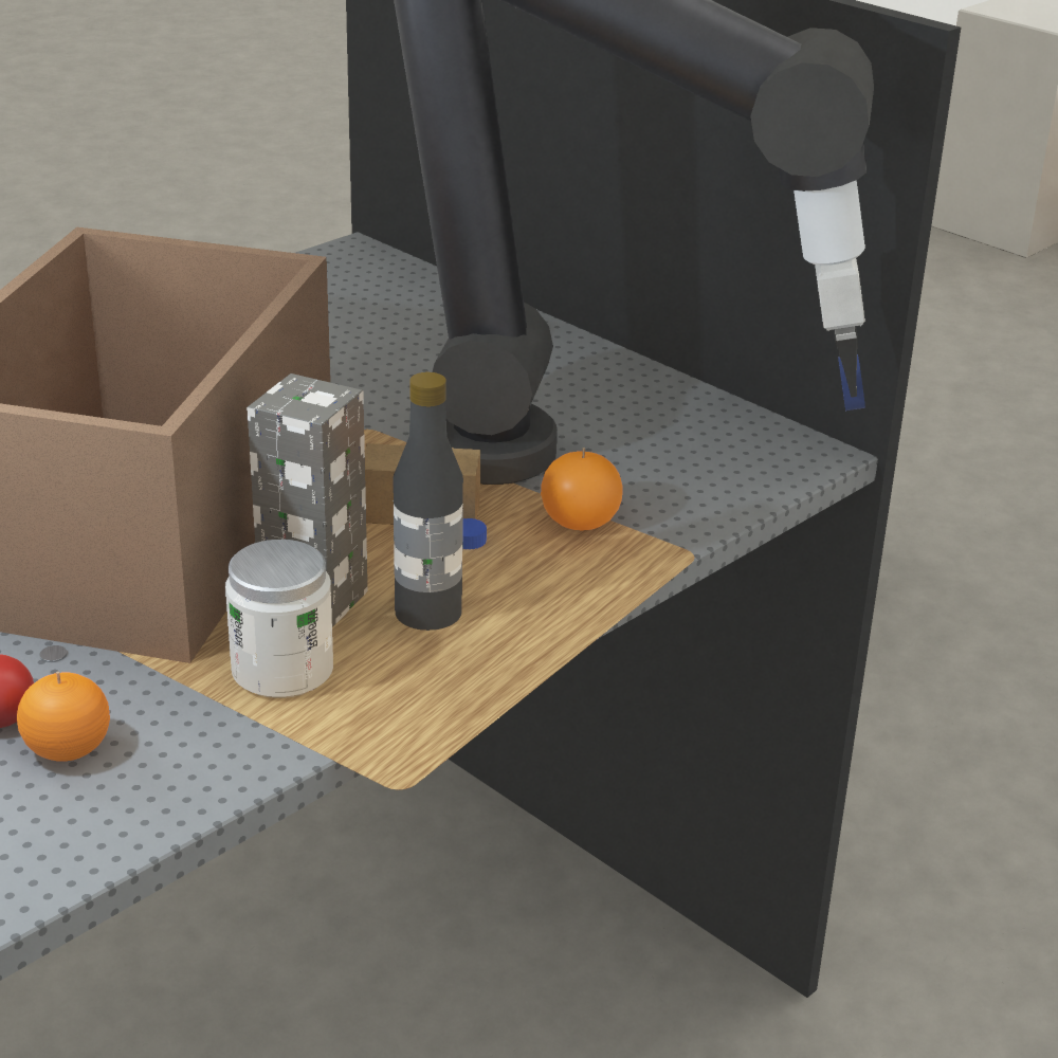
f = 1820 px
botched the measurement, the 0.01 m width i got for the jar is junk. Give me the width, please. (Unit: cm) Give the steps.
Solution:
Distance from the camera ≈ 149.4 cm
Edge pixels: (227, 620), (331, 617)
Span in the image = sqrt((331 - 227)^2 + (620 - 617)^2) = 104 px
Physical span = distance from the camera * span in the image / focal length = 149.4 * 104 / 1820 = 8.5 cm
